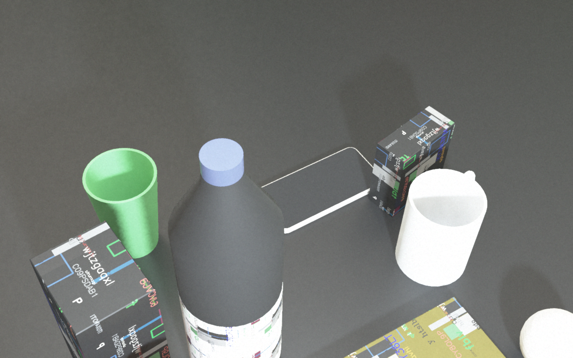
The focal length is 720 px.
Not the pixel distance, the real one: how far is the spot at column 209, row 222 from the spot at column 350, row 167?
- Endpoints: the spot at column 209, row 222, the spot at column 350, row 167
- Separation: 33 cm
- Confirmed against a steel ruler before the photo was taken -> I get 33 cm.
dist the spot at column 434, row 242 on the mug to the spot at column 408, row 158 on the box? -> It comes to 8 cm.
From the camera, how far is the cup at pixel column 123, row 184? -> The camera is 64 cm from the cup at pixel column 123, row 184.
